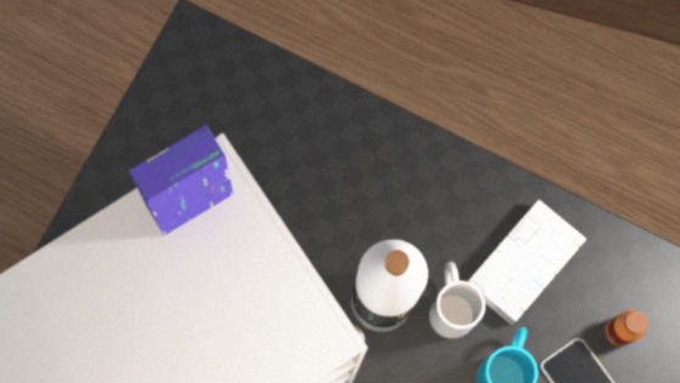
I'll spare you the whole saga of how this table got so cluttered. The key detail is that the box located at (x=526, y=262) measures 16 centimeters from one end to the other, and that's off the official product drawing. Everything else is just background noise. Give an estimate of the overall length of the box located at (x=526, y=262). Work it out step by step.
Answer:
Physical span ≈ 16.0 cm (as stated)
Answer: 16.0 cm
